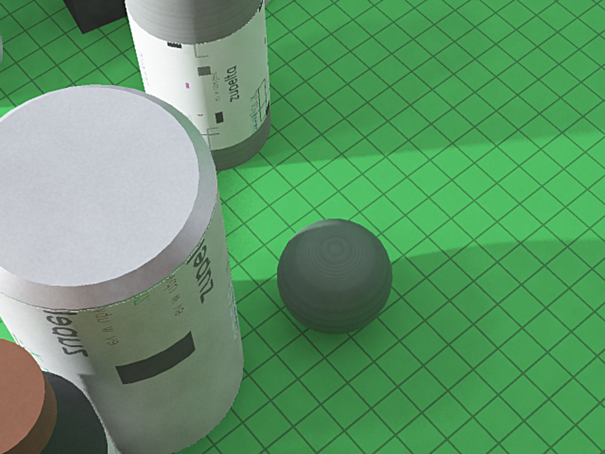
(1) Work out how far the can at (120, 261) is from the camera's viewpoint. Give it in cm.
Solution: 24.3 centimeters.
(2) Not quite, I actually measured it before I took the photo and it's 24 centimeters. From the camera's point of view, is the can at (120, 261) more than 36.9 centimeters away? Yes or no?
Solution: No.
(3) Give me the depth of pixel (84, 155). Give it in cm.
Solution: 25.5 centimeters.
